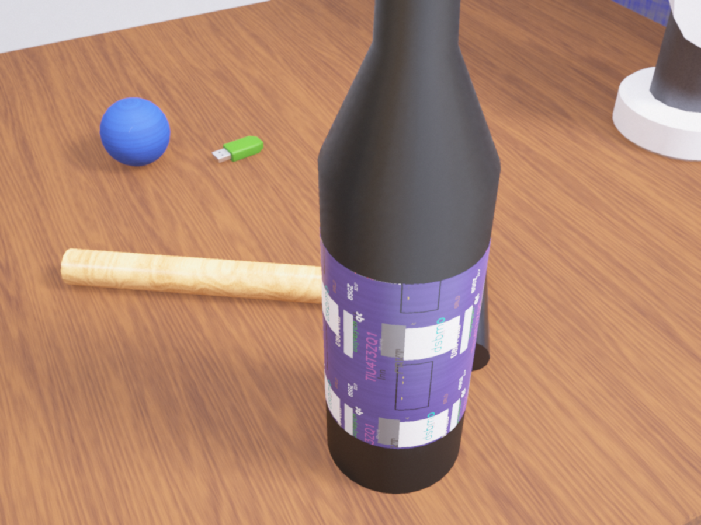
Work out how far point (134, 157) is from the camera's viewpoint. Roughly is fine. Depth: 25 inches.
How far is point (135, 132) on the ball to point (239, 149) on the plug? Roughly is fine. Close to 3 inches.
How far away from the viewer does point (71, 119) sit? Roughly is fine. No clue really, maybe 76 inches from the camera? The depth is 28 inches.
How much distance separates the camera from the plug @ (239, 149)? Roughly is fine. 26 inches.
